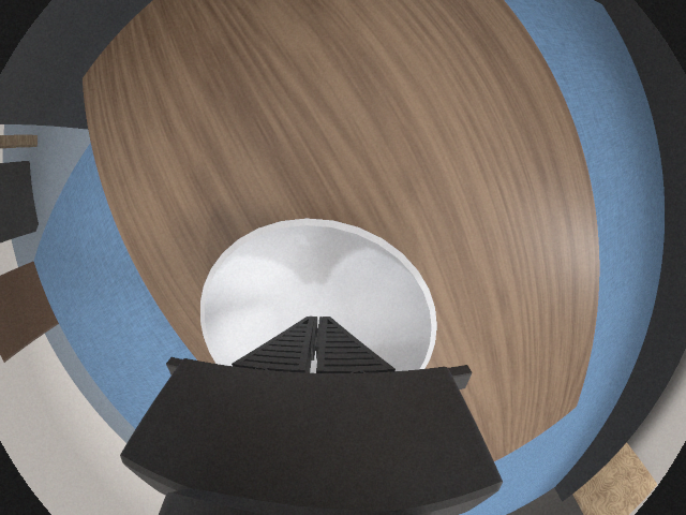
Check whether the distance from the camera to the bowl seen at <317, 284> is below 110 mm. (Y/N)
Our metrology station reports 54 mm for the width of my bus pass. N
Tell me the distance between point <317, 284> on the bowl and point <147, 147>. 155 mm
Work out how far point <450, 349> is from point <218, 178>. 194 mm
